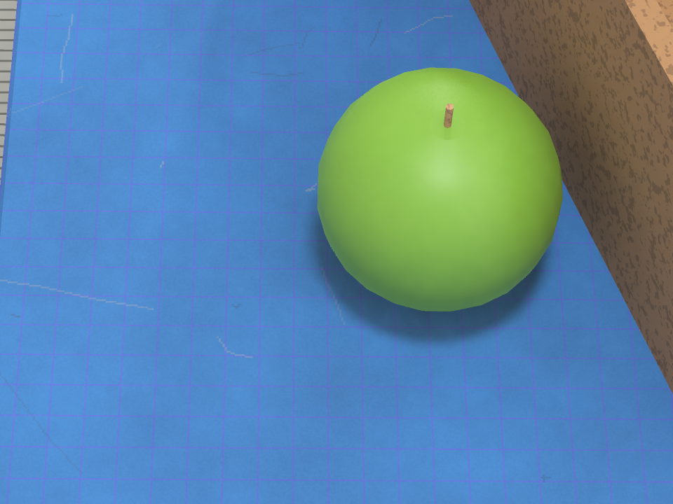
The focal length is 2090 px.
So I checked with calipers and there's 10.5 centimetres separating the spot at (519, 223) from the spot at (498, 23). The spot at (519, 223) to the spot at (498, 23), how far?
10.5 centimetres
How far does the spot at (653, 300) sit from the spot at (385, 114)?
9.5 centimetres
